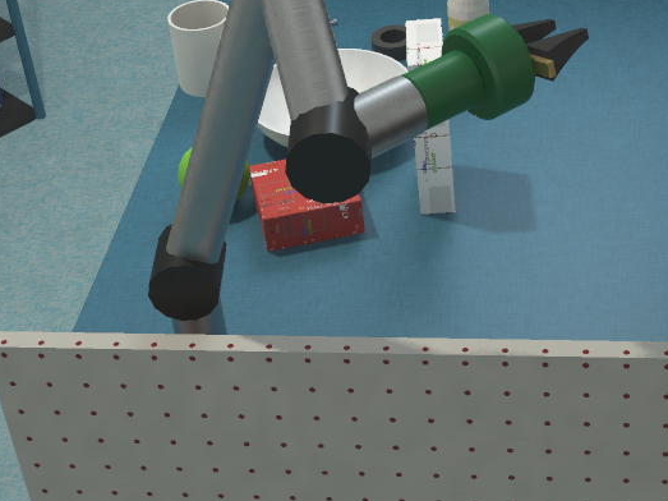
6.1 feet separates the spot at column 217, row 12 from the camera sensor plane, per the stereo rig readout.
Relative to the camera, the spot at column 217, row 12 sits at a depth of 6.1 feet.
